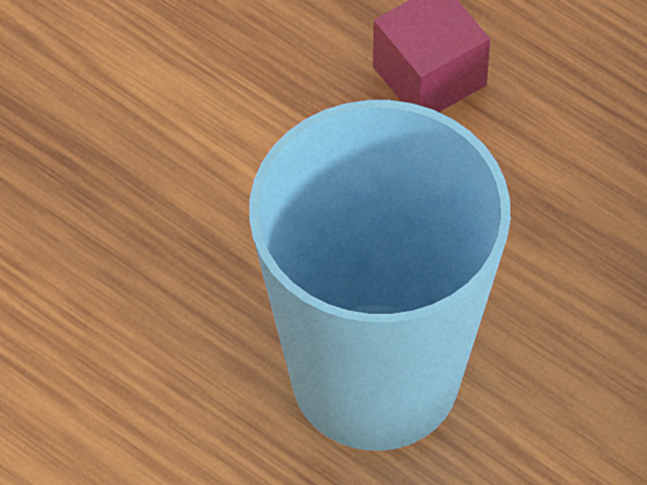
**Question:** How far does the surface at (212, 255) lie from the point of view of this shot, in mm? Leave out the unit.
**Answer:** 1163

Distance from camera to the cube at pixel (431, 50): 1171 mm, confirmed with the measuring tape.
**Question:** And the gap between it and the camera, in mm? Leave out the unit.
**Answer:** 1171

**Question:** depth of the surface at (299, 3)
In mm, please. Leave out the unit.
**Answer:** 1219

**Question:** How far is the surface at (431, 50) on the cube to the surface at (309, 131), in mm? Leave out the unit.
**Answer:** 125

